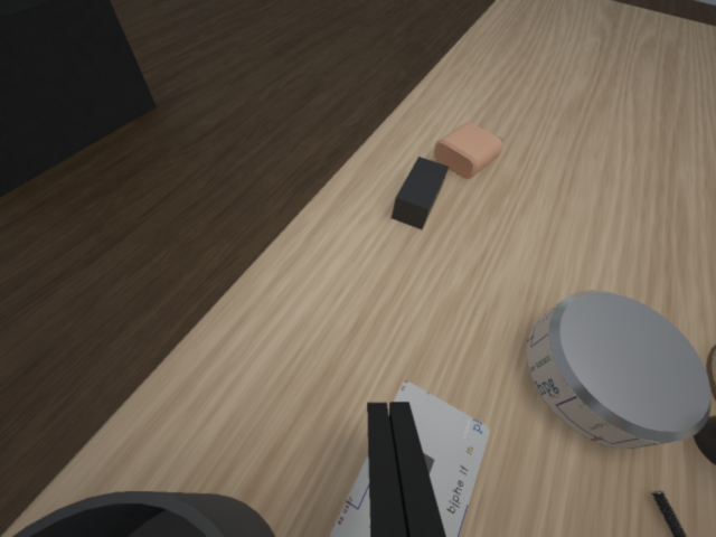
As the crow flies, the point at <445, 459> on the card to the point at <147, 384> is 6.7 in.
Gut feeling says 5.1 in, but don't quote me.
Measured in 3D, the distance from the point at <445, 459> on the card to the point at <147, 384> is 6.7 in.
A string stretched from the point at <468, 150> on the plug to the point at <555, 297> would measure 5.5 in.
